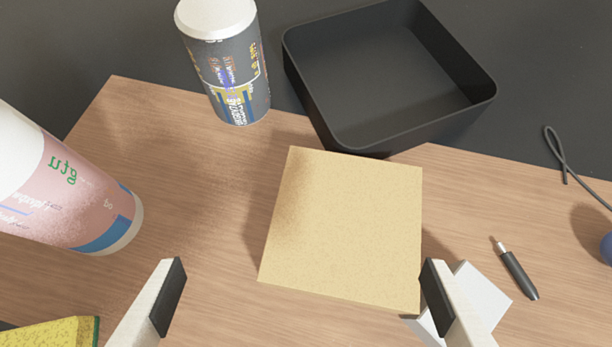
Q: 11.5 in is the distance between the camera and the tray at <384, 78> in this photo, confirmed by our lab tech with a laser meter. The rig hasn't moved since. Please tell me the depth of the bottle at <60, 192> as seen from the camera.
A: 6.1 in.
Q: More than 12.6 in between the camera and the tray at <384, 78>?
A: no
